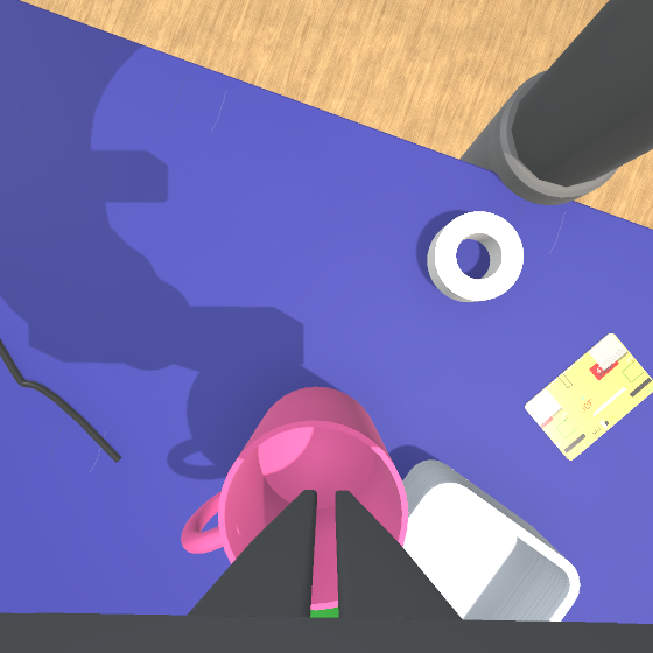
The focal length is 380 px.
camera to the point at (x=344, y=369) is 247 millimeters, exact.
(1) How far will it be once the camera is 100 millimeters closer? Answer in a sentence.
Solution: It works out to 147 millimeters.
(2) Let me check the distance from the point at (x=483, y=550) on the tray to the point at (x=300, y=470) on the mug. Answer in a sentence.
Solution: The segment joining the point at (x=483, y=550) on the tray and the point at (x=300, y=470) on the mug has a length of 130 millimeters.
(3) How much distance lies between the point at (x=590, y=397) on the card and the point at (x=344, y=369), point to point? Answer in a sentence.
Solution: The straight-line distance between the point at (x=590, y=397) on the card and the point at (x=344, y=369) is 162 millimeters.
